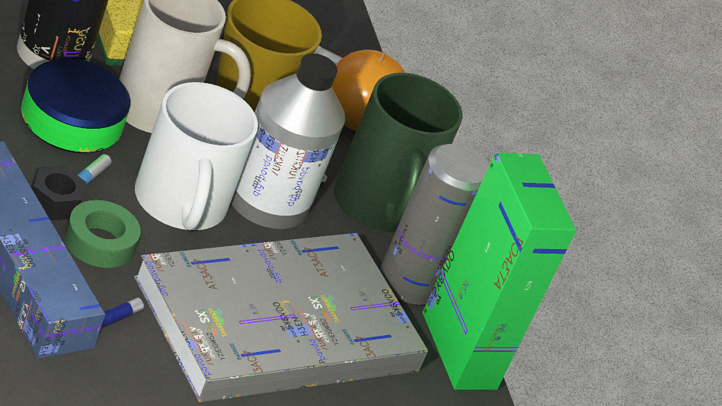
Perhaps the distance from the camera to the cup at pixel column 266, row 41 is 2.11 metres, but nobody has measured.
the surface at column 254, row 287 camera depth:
1.84 metres
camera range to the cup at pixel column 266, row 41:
2.05 metres
